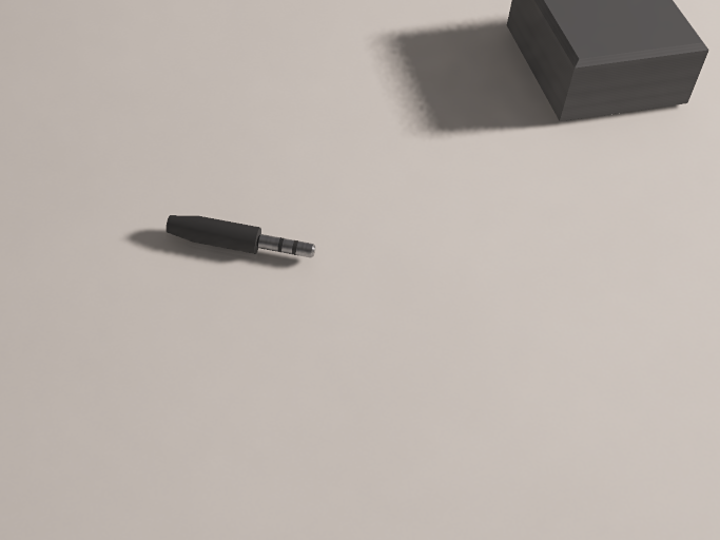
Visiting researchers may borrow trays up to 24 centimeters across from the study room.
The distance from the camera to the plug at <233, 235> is 25 centimeters.
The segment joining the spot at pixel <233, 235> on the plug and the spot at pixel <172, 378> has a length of 4 centimeters.
